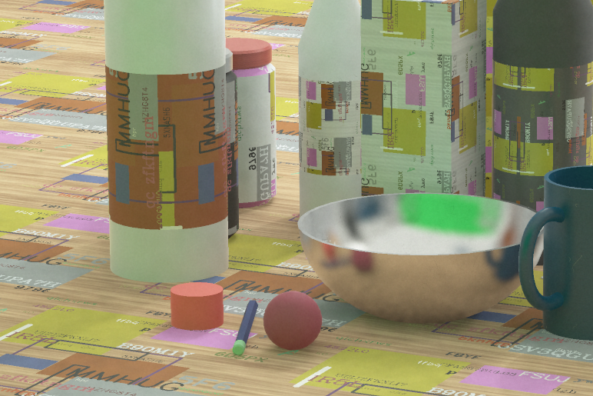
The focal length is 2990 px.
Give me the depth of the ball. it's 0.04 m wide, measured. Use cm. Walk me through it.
True size ≈ 4.0 cm (as stated)
Endpoints: (263, 320), (321, 320)
Size in pixels = 321 − 263 = 58 px
Depth = focal length × true size / size in pixels = 2990 × 4.0 / 58 = 206.2 cm
